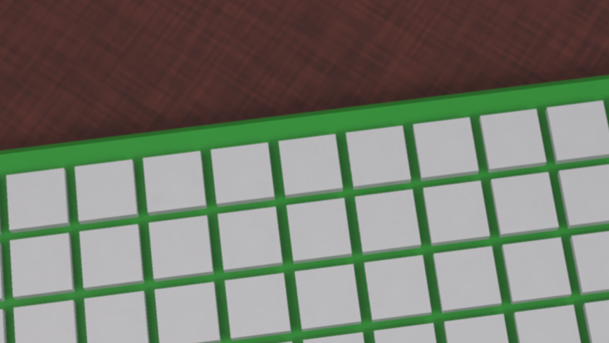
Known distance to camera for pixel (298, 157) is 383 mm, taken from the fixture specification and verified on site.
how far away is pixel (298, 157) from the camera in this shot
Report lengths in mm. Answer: 383 mm
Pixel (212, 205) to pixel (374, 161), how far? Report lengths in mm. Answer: around 47 mm
